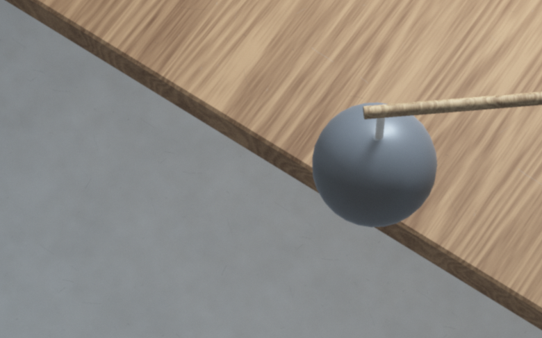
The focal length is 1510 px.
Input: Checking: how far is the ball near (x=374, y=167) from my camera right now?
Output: 708mm
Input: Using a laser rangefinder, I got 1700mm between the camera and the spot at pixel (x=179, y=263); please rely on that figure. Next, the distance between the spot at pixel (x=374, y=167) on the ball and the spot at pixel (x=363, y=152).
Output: 9mm
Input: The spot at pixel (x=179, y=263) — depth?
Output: 1700mm
